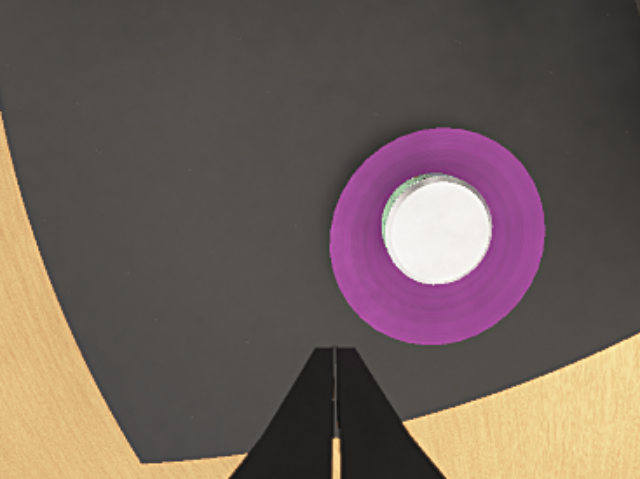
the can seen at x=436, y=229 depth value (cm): 31.9
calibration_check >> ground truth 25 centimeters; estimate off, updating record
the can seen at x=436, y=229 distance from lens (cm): 25
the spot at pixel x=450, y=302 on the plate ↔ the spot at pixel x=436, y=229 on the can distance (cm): 6.6
